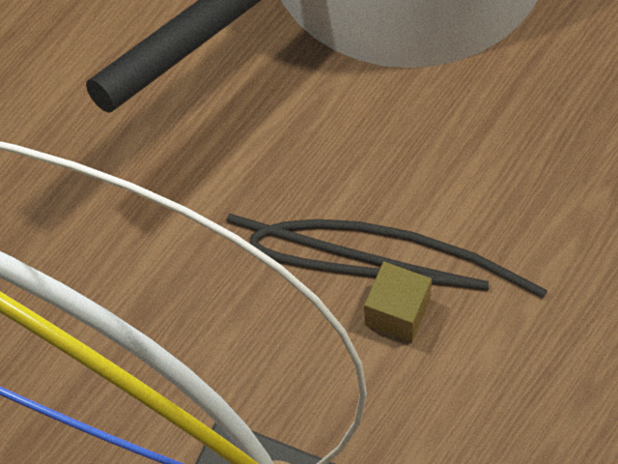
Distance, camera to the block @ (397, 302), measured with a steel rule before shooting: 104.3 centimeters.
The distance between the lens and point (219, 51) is 117.9 centimeters.
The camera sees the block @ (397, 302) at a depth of 104.3 centimeters.
